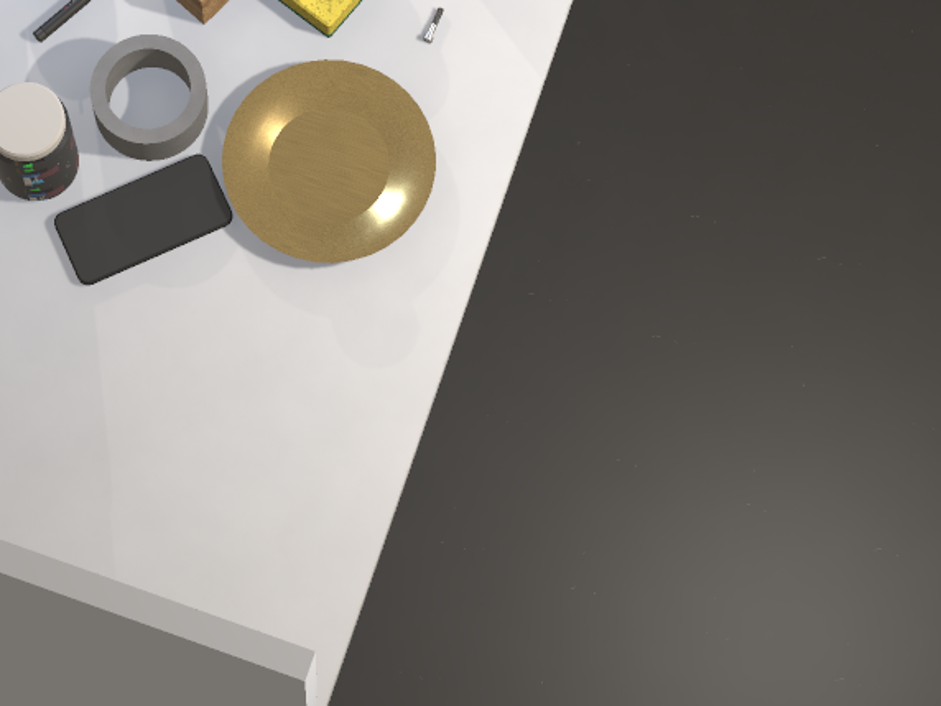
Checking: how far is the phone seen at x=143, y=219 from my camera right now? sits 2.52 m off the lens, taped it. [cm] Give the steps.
Distance = 252.0 cm (from the question)
There's nothing to calculate: the depth is 252.0 cm.
